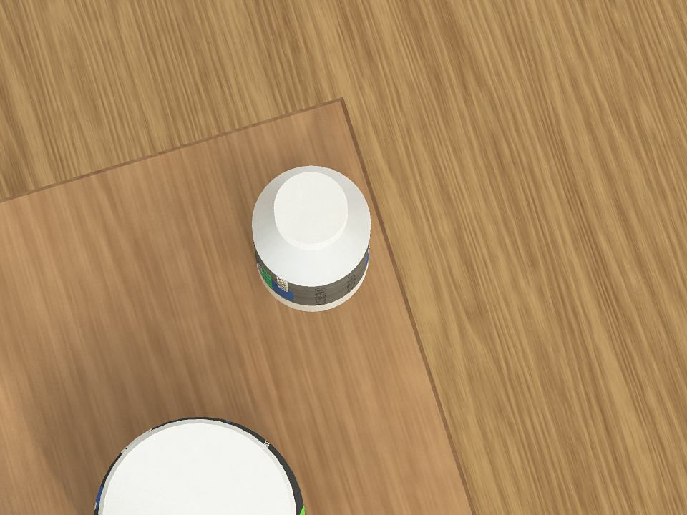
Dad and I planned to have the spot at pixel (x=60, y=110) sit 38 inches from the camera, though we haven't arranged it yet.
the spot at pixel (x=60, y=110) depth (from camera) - 81.9 inches
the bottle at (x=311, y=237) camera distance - 44 inches
